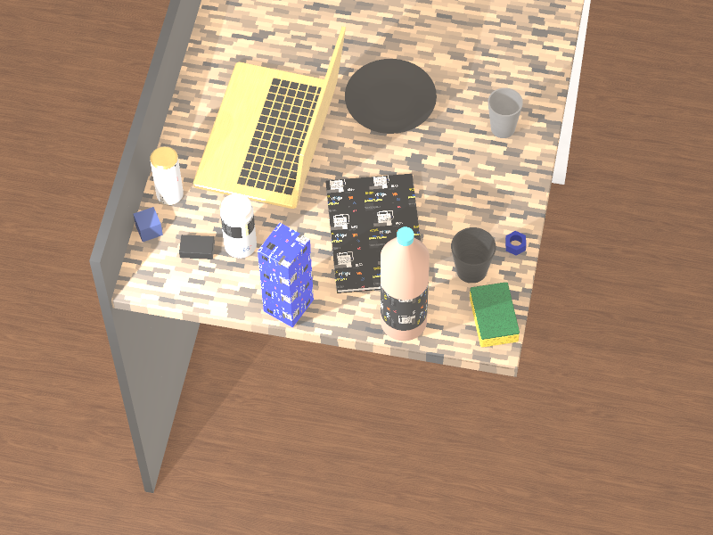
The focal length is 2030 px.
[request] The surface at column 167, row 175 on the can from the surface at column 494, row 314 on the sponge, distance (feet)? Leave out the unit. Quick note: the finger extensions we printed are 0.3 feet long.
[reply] 2.2
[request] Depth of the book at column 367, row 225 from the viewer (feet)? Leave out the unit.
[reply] 12.9
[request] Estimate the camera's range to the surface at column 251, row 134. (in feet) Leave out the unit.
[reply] 13.3
